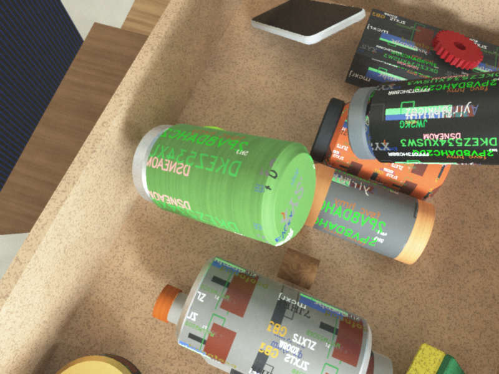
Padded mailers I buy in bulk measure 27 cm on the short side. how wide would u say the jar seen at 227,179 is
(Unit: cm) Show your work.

Distance ~ 28.3 cm
Opposite edges: (209, 224), (238, 133)
Apparent size = sqrt((238 - 209)**2 + (224 - 133)**2) = 96 px
Focal length ~ 400 px
Actual size = distance * apparent size / focal length = 28.3 * 96 / 400 = 6.8 cm
